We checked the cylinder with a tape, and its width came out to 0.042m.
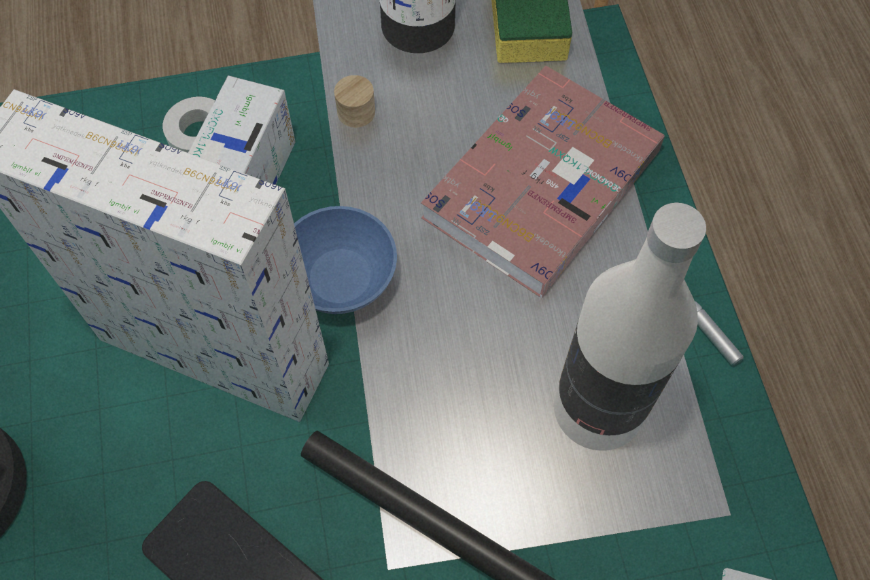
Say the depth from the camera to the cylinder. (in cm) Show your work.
True size ≈ 4.2 cm, as given
Opposite edges: (336, 103), (373, 99)
Apparent size = √((373 − 336)² + (103 − 99)²) = 37 px
Focal length ≈ 980 px
Distance from the camera = focal length × true size / apparent size = 980 × 4.2 / 37 = 111.2 cm
